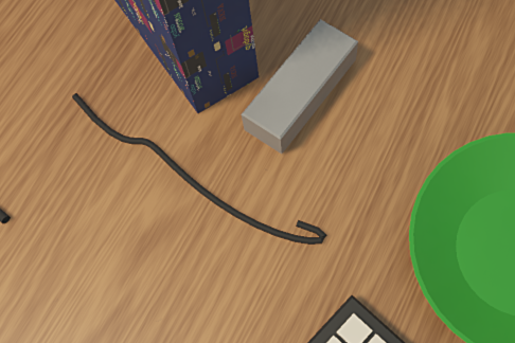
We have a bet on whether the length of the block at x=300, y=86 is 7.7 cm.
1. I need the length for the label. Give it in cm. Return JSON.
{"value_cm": 9.9}
